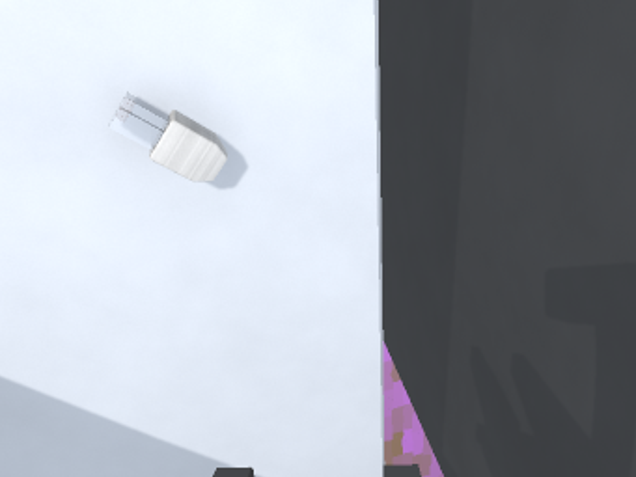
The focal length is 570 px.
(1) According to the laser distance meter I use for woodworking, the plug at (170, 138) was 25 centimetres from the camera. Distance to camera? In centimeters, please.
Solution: 25 cm
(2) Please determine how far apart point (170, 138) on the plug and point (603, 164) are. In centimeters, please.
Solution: about 22.8 cm
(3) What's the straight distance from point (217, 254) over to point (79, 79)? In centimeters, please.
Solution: about 10.3 cm
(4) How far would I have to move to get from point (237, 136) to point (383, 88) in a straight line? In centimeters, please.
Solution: about 47.9 cm
